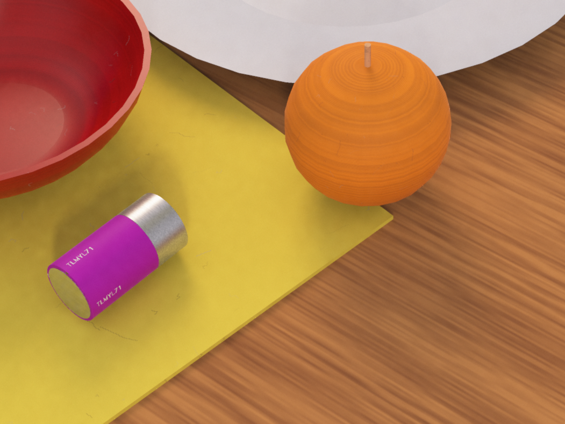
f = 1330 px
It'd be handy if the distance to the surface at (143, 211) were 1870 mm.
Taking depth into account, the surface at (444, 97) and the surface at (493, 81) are 83 mm apart.
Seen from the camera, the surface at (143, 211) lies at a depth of 512 mm.
